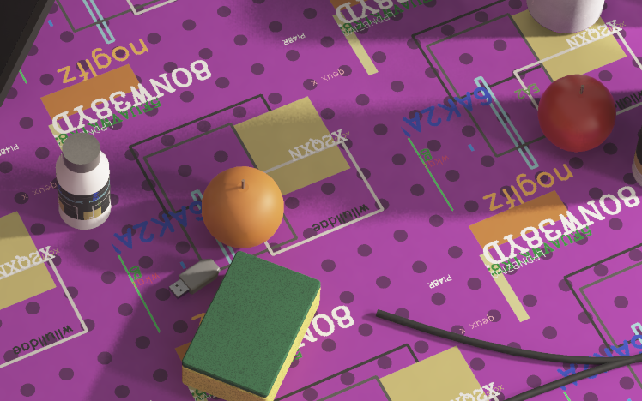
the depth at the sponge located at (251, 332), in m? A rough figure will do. 2.2 m.
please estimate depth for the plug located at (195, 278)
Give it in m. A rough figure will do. 2.2 m.
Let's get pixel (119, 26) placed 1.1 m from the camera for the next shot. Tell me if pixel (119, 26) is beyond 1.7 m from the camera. Yes.
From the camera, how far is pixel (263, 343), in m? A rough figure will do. 2.2 m.
